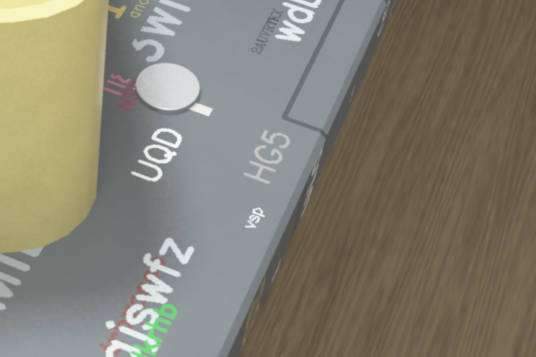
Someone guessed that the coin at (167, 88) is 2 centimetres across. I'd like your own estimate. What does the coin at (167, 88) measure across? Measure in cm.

I'd estimate 1.9 centimetres.

